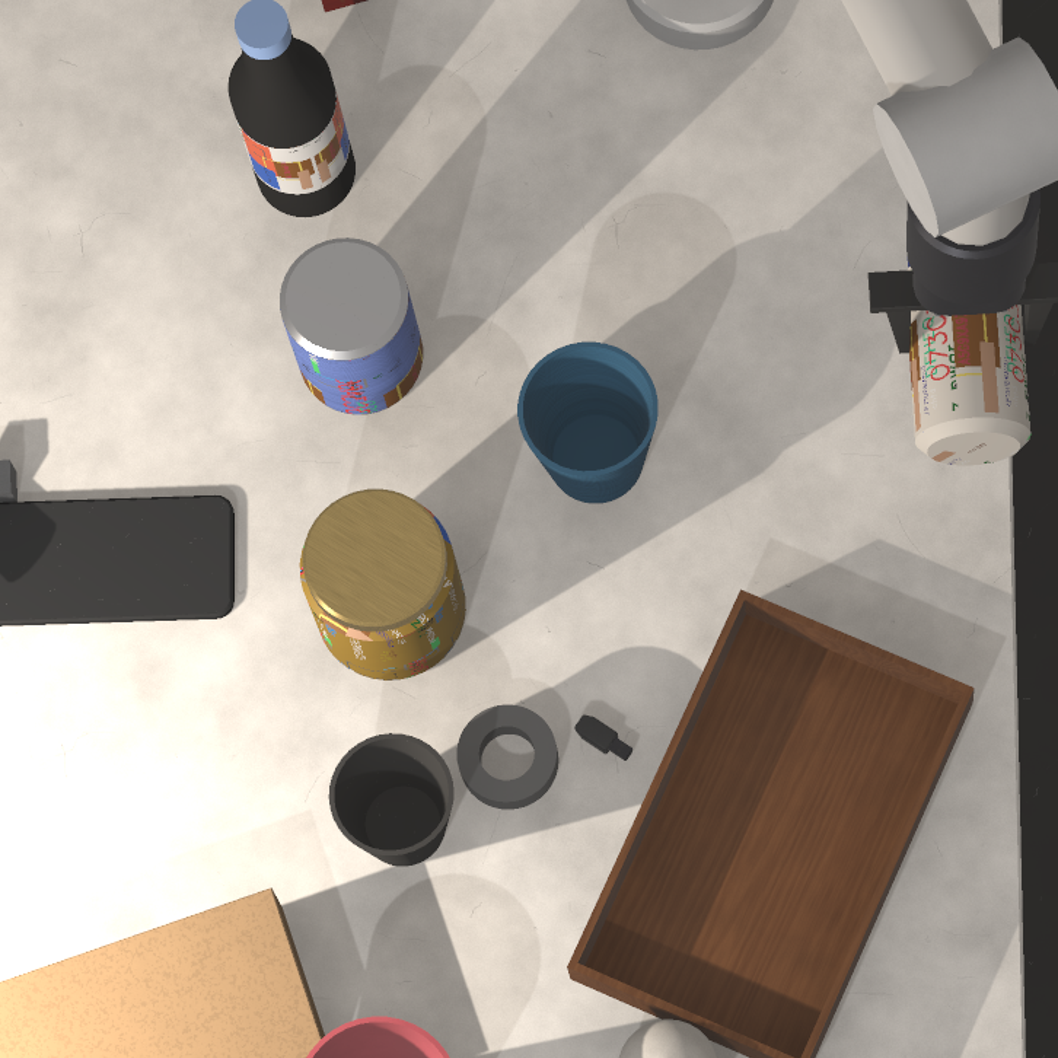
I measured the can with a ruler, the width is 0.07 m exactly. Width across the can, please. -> The answer is 0.07 m.
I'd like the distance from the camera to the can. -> The camera is 2.69 m from the can.
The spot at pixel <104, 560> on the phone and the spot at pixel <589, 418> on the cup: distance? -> 0.29 m
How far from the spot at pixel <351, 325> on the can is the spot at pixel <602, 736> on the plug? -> Straight line: 0.27 m.
